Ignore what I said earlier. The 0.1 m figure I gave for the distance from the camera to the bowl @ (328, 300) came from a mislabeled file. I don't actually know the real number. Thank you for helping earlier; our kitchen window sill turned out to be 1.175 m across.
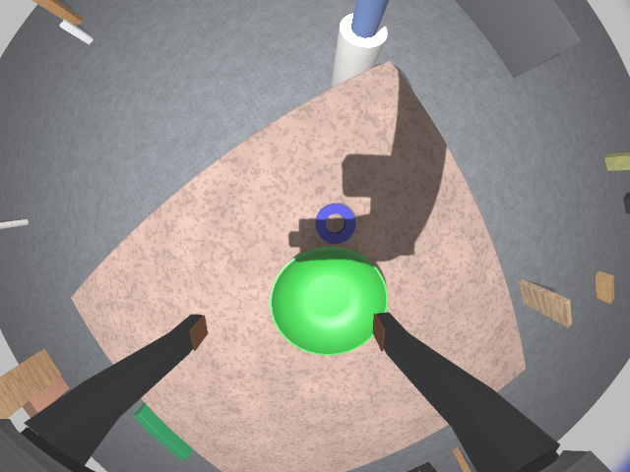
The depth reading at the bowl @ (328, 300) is 0.446 m.
